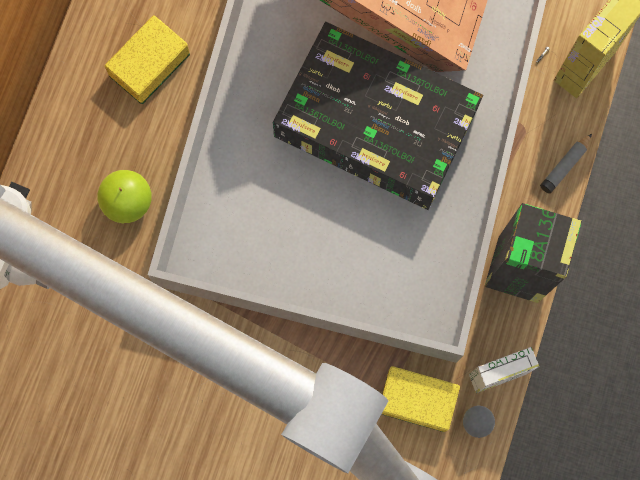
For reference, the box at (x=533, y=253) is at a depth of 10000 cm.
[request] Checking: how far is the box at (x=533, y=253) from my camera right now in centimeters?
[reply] About 145 cm, going by the photo. Is 10000 cm a typo?
